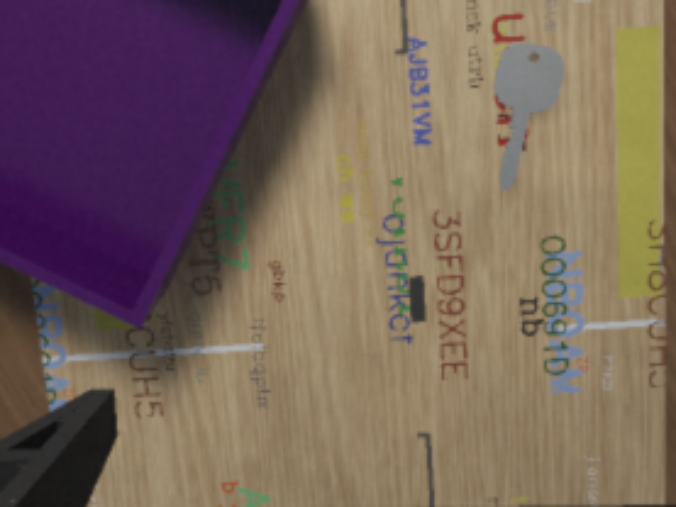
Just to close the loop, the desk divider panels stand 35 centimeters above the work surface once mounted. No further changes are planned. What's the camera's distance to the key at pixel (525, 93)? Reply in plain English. 37.7 centimeters, roughly.
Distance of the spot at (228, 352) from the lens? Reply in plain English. 40.8 centimeters or so.
